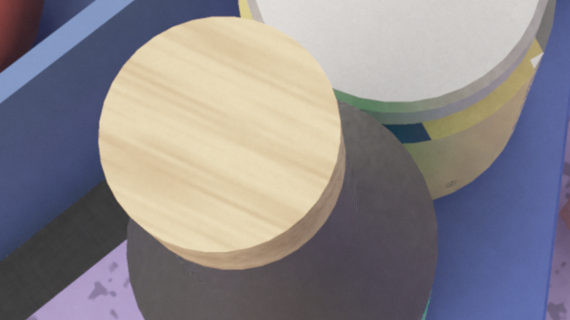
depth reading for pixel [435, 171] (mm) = 345
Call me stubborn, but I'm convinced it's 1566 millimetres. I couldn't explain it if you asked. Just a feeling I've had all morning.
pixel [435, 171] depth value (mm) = 345
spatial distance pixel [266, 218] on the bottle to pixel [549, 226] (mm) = 242
